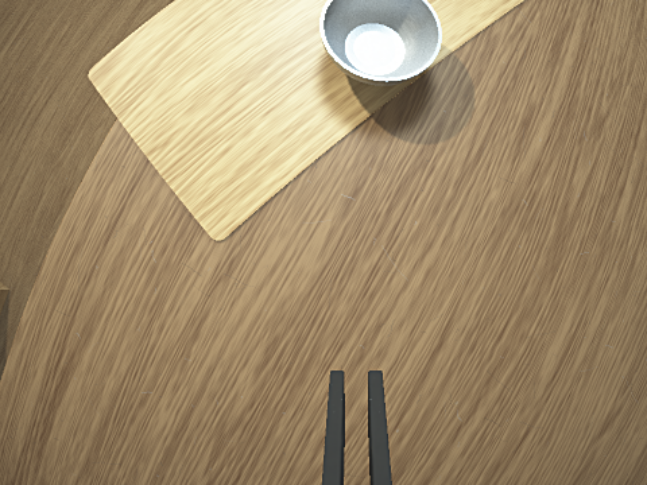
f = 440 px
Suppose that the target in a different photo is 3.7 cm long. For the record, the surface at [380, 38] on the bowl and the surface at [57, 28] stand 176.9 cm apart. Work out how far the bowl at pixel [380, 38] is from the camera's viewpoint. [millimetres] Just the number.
529

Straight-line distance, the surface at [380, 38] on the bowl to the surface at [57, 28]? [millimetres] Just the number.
1769

